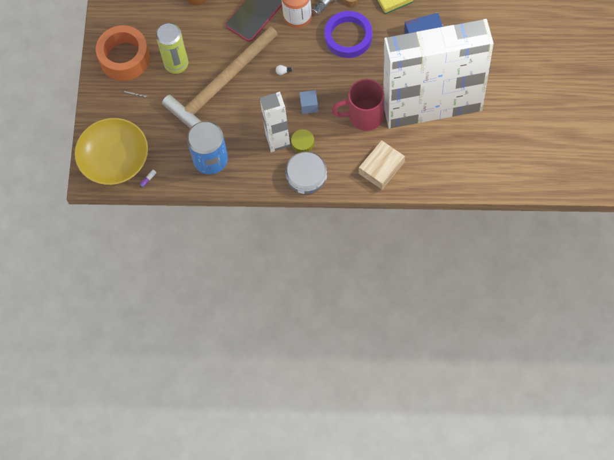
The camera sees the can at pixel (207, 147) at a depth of 2.82 m.
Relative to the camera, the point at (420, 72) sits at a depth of 2.73 m.
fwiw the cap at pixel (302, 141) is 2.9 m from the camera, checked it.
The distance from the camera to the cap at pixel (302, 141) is 2.9 m.
